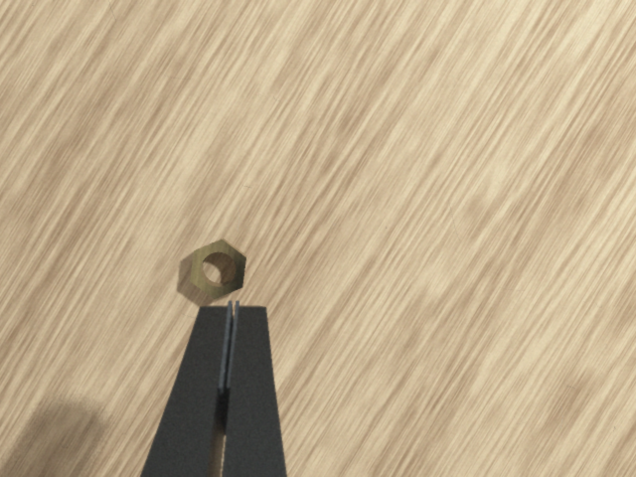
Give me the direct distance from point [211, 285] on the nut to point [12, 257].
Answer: Between point [211, 285] on the nut and point [12, 257], the distance is 7.5 cm.
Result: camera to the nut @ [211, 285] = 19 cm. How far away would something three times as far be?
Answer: That comes to 57 cm.
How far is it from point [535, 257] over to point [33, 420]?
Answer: A string stretched from point [535, 257] to point [33, 420] would measure 21 cm.
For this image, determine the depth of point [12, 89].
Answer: The distance between the lens and point [12, 89] is 18.7 cm.
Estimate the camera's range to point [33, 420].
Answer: Point [33, 420] sits 19.3 cm from the camera.
